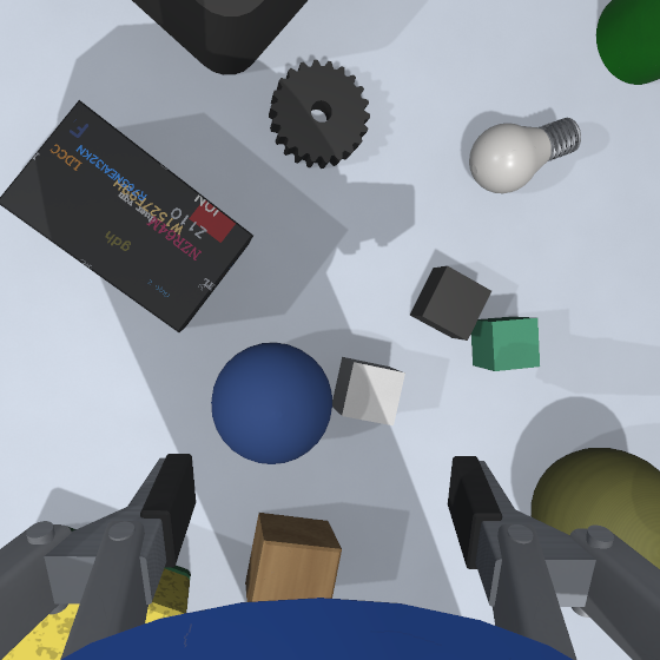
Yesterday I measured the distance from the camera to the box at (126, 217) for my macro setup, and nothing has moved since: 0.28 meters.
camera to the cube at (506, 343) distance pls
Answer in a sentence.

The camera is separated from the cube at (506, 343) by 0.346 meters.

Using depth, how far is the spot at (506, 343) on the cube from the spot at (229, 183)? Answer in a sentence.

The direct distance between the spot at (506, 343) on the cube and the spot at (229, 183) works out to 0.194 meters.

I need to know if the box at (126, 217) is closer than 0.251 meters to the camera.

no

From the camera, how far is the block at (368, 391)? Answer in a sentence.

The distance between the lens and the block at (368, 391) is 0.329 meters.

